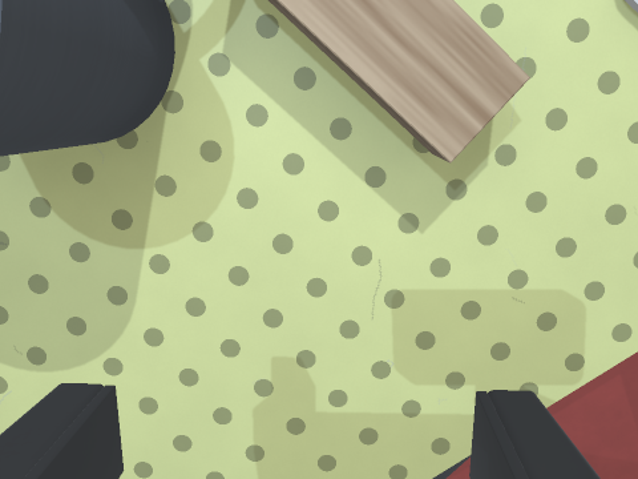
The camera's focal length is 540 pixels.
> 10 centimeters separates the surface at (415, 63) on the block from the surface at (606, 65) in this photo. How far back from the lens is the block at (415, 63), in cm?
19 centimeters
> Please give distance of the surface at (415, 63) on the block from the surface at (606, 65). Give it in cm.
10 centimeters
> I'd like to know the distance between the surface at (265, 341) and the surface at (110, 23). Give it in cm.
16 centimeters
